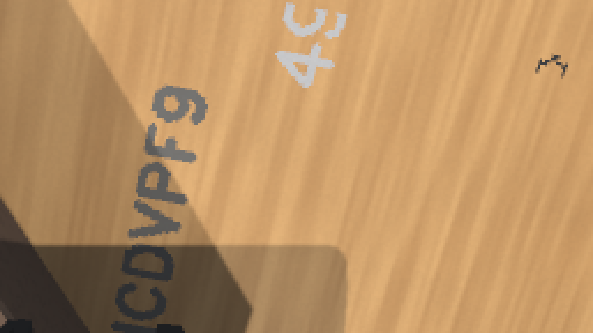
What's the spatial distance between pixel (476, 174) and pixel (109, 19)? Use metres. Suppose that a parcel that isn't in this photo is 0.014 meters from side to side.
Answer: Approx. 0.073 meters
